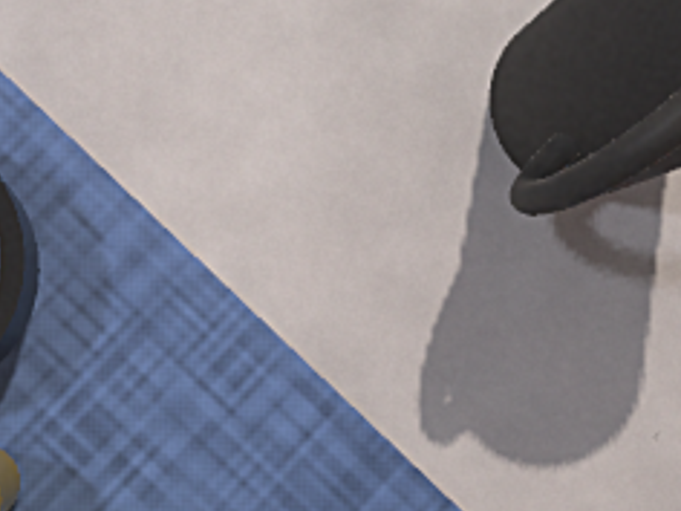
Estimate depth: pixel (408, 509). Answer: About 222 millimeters
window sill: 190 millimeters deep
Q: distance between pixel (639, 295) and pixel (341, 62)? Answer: About 137 millimeters
